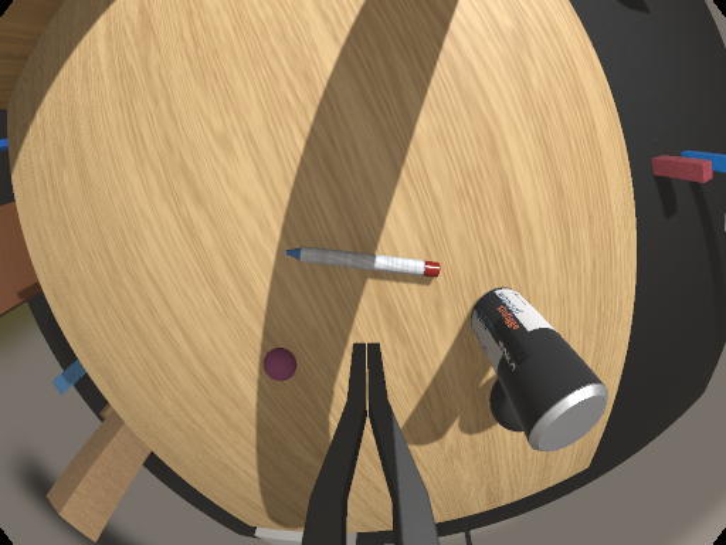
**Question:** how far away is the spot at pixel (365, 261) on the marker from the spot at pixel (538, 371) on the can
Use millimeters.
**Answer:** 139 mm

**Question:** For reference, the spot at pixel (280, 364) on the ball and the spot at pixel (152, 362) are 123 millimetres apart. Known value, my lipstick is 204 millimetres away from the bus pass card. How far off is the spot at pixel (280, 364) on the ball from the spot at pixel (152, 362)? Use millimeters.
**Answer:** 123 mm

